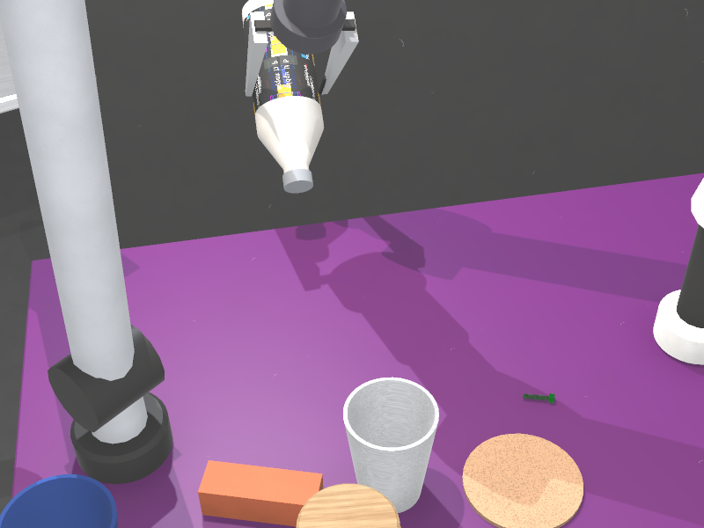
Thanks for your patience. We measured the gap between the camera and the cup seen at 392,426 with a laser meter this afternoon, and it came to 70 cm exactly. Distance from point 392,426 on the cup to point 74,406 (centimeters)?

21.9 centimeters

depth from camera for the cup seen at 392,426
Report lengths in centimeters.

70 centimeters.

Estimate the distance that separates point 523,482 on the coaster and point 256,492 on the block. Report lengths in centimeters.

18.8 centimeters

